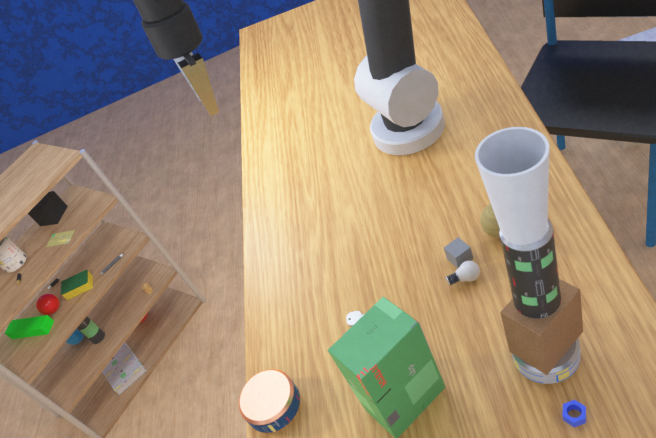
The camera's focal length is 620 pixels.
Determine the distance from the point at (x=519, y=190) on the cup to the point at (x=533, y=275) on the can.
~13.5cm.

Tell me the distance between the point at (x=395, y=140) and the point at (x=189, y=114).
~242.5cm.

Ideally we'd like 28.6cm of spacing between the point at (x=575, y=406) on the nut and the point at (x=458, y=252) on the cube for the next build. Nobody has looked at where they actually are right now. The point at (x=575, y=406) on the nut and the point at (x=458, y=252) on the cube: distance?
~27.8cm.

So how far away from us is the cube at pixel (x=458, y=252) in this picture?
~93.7cm.

